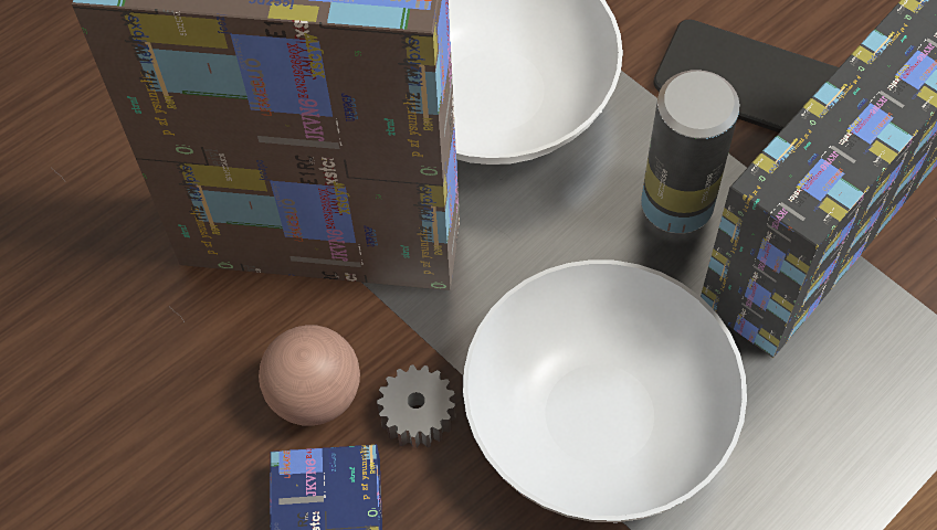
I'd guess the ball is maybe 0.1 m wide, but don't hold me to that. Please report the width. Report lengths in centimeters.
6.4 centimetres
